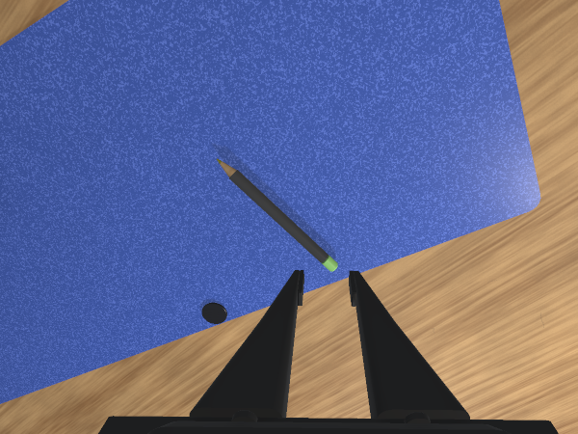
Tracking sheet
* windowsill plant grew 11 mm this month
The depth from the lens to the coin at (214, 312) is 262 mm.
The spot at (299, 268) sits 238 mm from the camera.
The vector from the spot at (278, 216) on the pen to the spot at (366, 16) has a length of 128 mm.
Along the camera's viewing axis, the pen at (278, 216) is 214 mm out.
